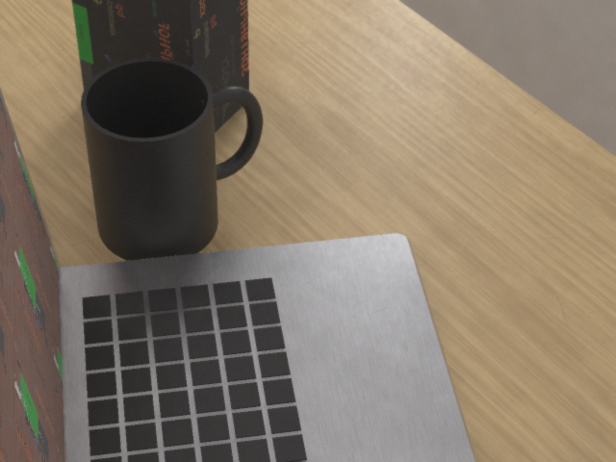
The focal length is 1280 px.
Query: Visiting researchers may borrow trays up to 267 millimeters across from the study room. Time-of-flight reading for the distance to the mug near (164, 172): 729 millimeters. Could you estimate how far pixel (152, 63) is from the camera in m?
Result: Approximately 0.762 m.
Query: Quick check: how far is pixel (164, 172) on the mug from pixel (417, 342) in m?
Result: Approximately 0.173 m.
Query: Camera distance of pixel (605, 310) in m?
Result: Approximately 0.762 m.
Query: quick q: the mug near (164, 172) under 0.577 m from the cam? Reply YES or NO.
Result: NO.
